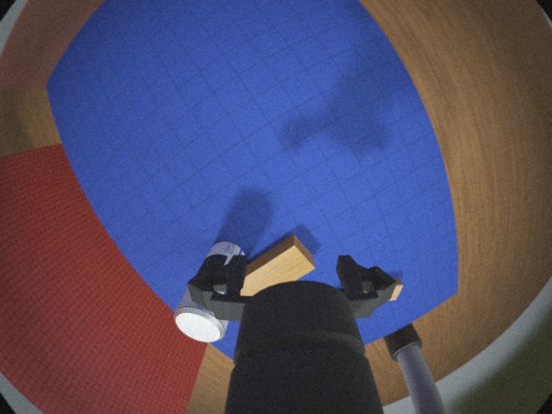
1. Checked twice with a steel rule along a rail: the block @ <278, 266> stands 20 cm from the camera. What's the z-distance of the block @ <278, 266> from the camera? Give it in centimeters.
20
